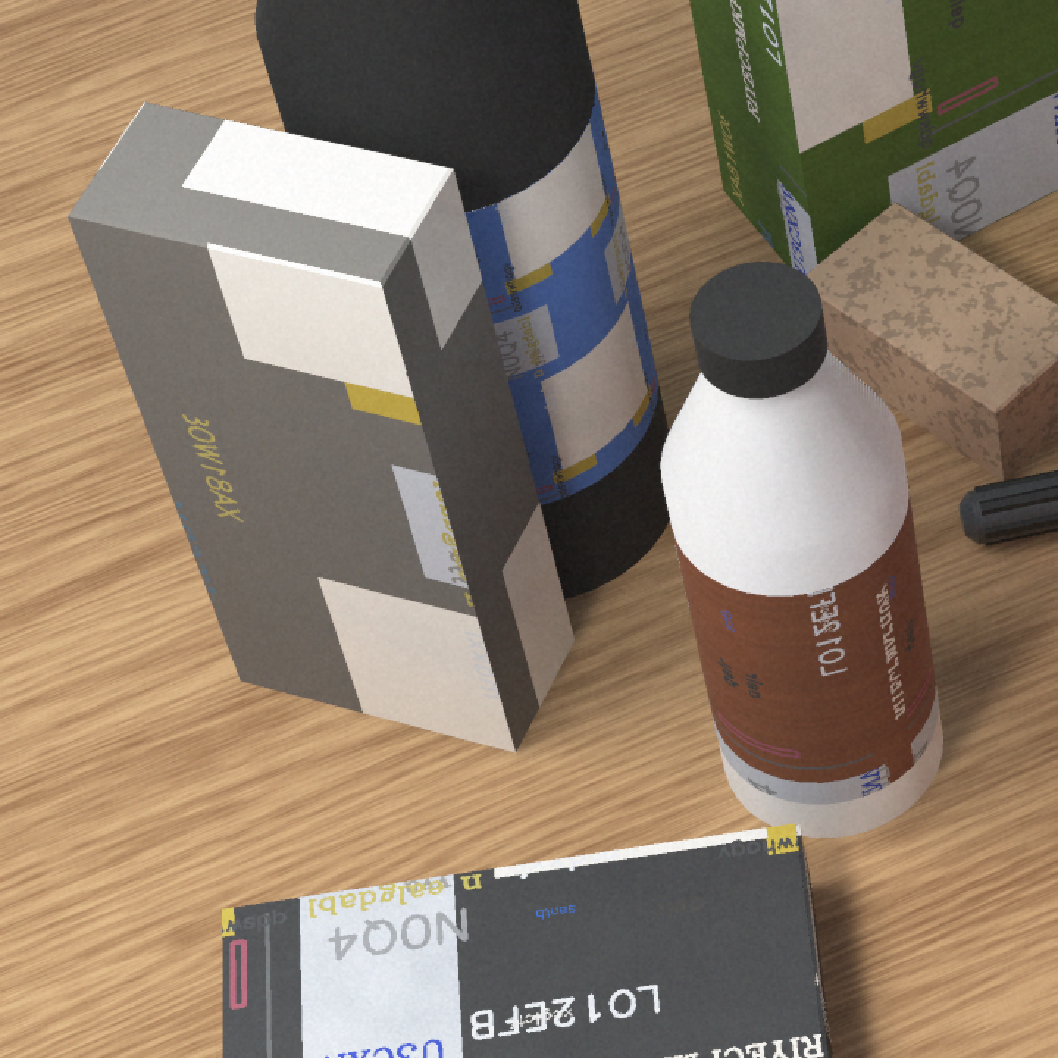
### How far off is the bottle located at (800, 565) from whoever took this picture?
~89.5 cm.

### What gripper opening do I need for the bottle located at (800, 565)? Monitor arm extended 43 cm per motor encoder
~5.6 cm.

